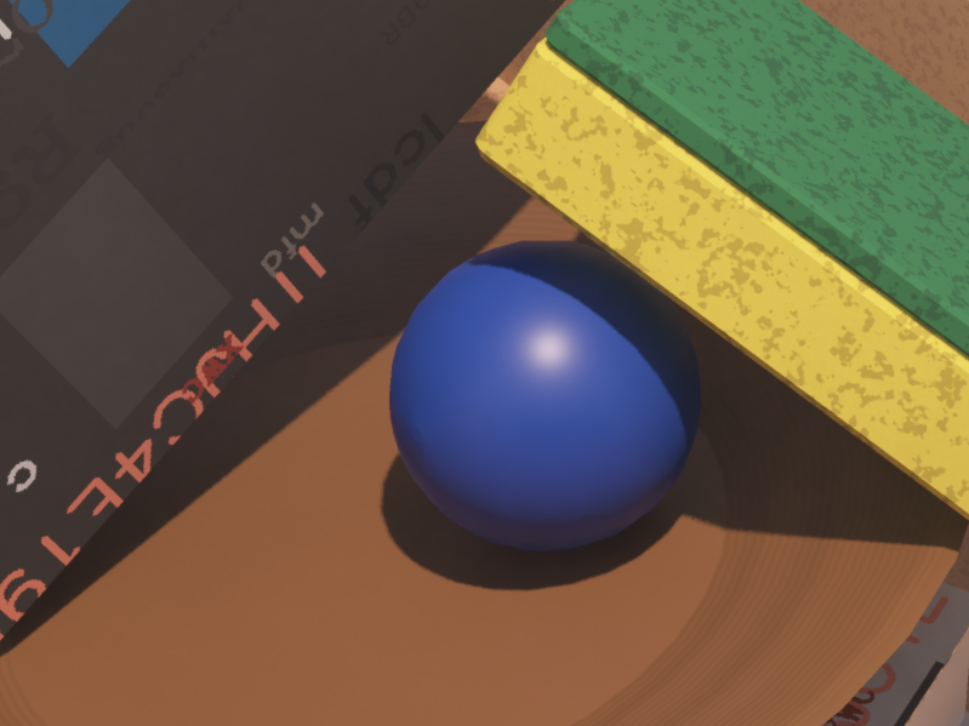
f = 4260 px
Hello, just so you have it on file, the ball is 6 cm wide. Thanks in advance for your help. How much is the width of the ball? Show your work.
True span = 6.0 cm, as given
Answer: 6.0 cm
